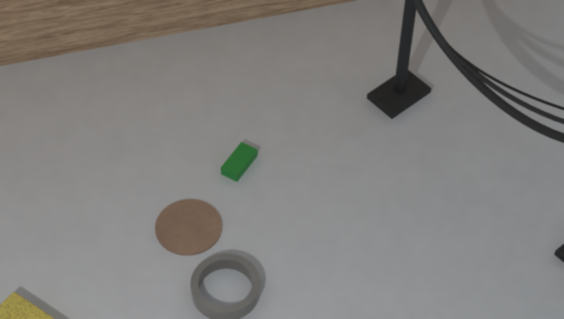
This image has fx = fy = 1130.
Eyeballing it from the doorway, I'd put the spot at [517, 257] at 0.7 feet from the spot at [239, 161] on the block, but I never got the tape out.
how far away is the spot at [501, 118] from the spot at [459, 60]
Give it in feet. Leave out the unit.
0.7

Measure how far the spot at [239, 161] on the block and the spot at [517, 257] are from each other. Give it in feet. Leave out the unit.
1.4

